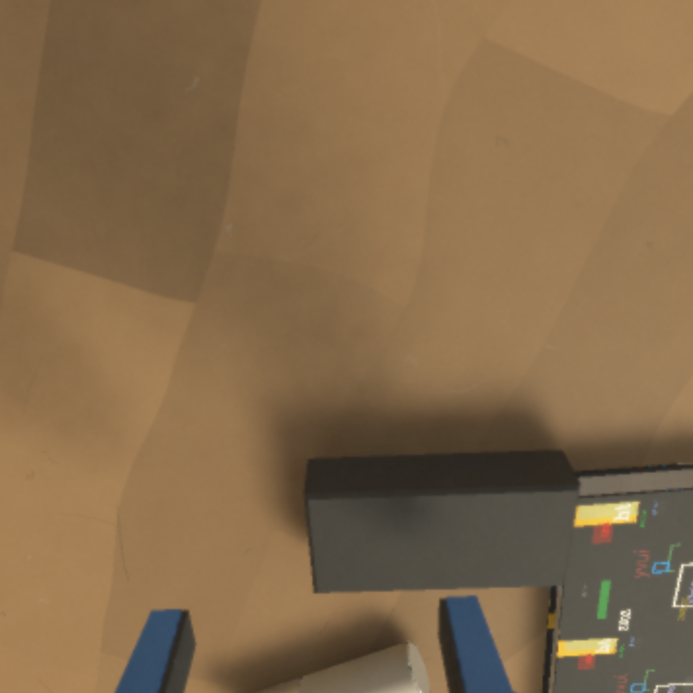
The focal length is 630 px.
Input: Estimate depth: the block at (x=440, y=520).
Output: 0.154 metres, roughly.
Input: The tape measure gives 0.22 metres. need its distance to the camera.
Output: It's 0.22 metres.
